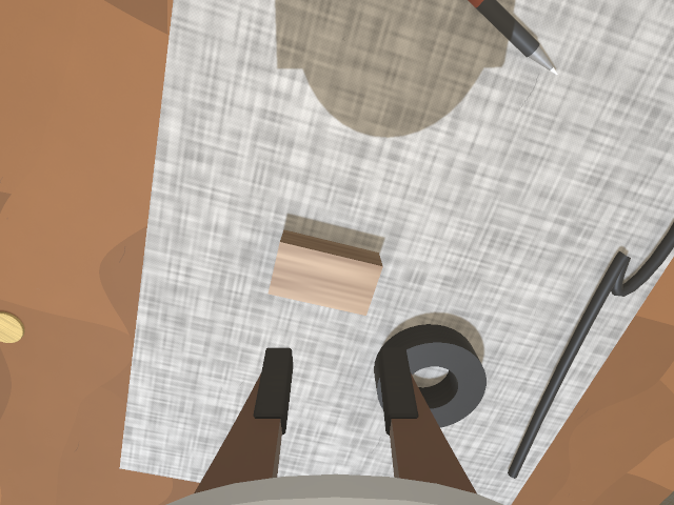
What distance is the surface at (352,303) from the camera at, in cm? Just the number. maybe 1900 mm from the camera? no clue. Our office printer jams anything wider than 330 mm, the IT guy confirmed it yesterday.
22

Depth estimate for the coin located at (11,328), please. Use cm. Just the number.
24.2

